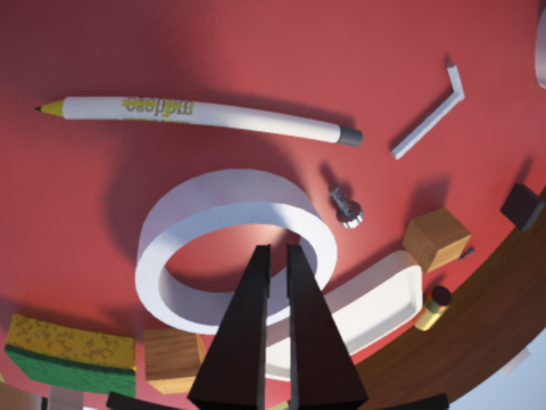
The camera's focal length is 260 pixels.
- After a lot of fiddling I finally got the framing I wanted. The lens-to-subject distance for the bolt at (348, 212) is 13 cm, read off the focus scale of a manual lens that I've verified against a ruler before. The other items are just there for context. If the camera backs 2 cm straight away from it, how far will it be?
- 15 cm.
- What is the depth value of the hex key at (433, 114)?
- 11.5 cm.
